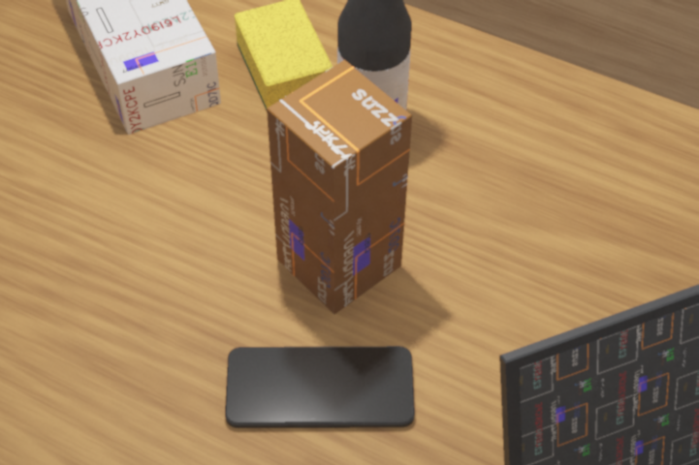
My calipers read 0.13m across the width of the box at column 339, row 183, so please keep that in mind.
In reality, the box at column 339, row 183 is 0.13m wide.
